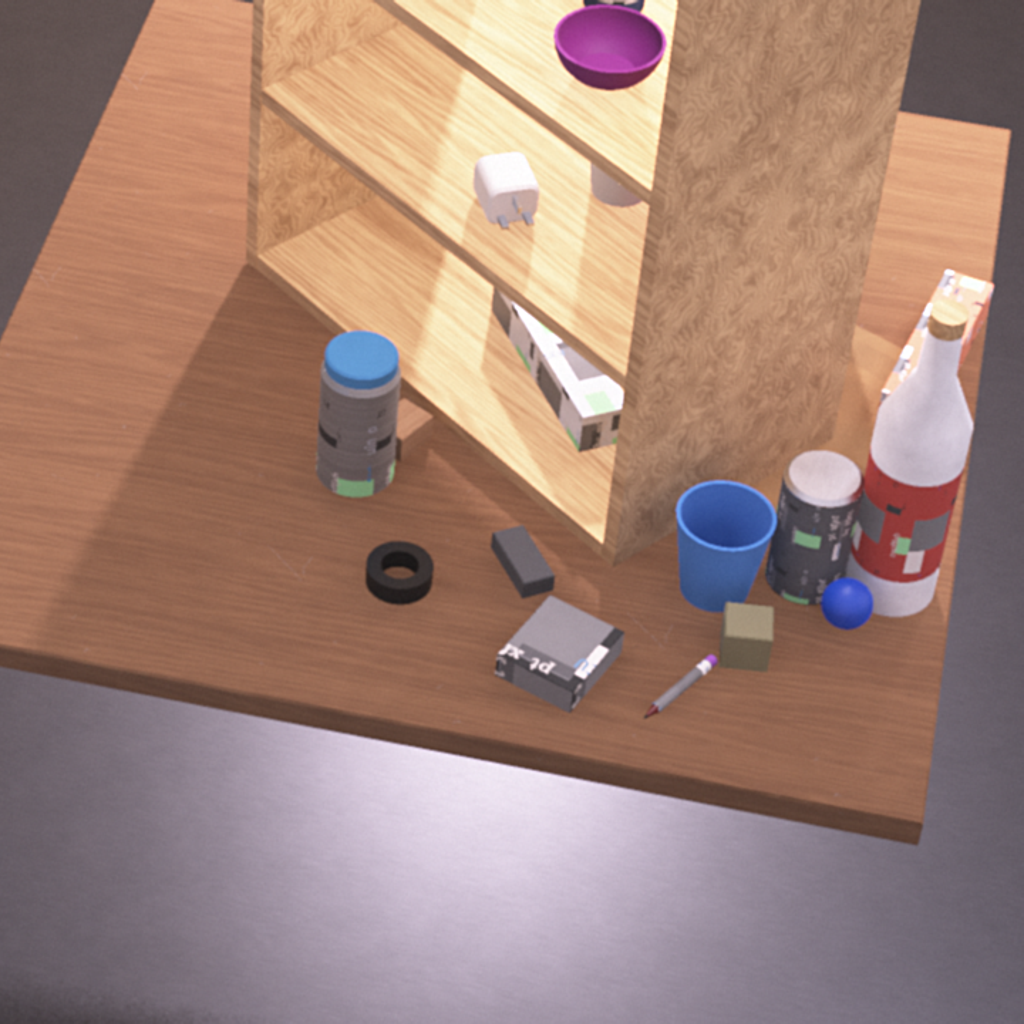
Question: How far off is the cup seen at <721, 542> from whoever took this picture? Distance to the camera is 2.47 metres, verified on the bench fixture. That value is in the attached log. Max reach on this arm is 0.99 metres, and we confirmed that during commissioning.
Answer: 2.47 metres

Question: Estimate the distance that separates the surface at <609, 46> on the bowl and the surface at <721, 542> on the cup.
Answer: 0.39 metres

